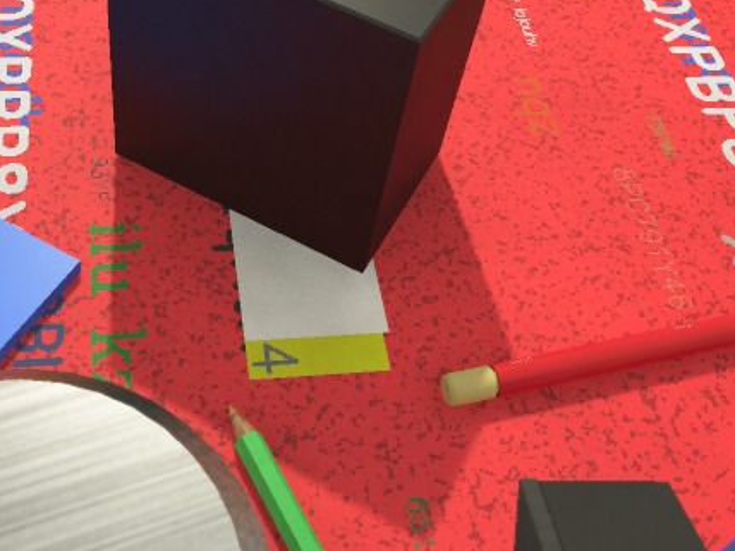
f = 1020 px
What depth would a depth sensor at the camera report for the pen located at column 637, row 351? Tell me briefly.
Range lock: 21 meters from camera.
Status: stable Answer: Roughly 0.29 meters. The 21 meters figure must have the wrong number or unit.
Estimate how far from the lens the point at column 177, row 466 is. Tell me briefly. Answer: 0.127 meters.
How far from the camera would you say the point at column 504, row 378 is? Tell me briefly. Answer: 0.278 meters or so.
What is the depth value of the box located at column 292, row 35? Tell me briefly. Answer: Maybe 0.245 meters.
